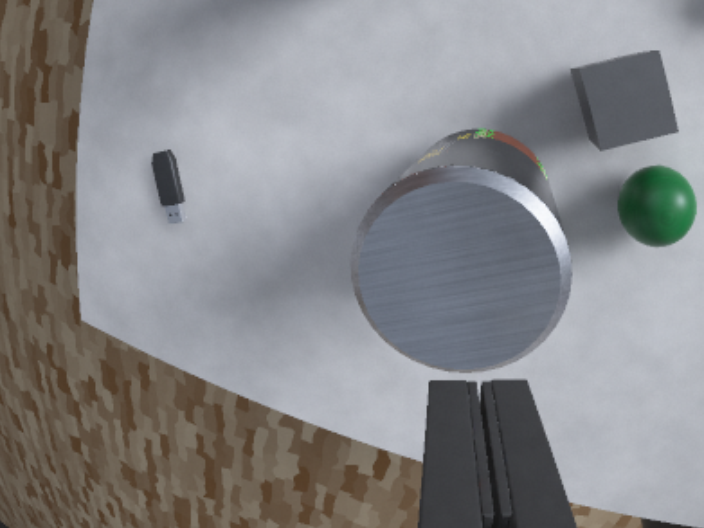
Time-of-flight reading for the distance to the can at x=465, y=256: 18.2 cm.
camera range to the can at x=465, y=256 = 18.2 cm.
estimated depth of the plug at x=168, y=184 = 35.4 cm.
